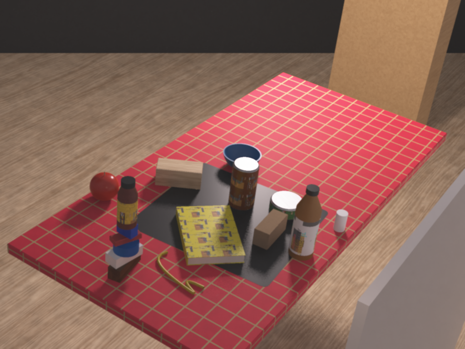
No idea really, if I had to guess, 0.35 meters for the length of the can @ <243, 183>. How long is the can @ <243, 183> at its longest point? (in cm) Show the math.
Depth ≈ 190.2 cm
Endpoints: (240, 210), (247, 157)
Size in the image = √((247 - 240)² + (210 - 157)²) = 53 px
Focal length ≈ 760 px
Physical size = depth × size in the image / focal length = 190.2 × 53 / 760 = 13.3 cm
